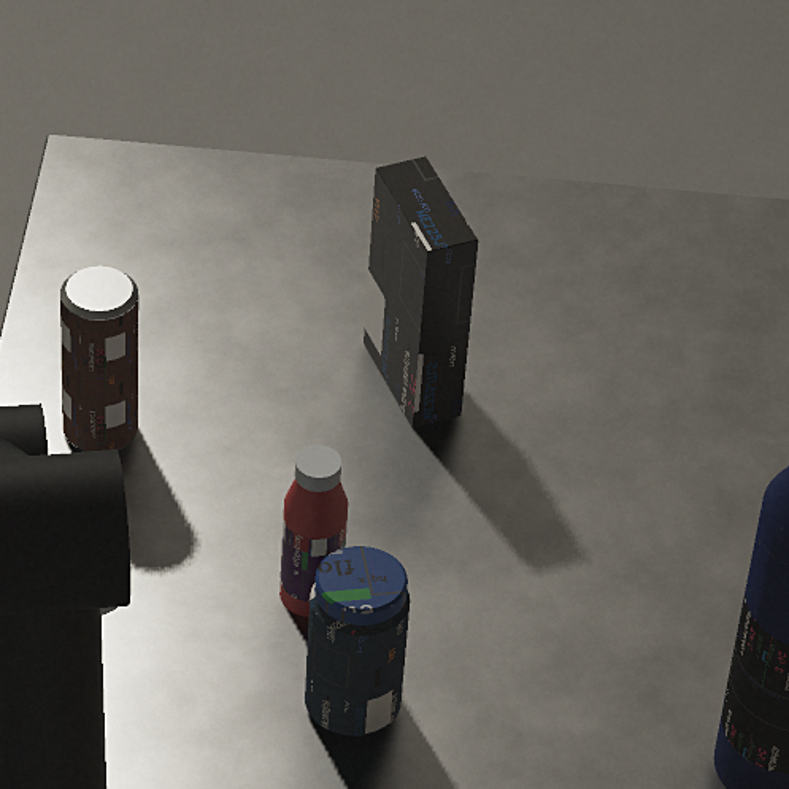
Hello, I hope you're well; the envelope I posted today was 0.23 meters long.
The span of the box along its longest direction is 0.19 meters.
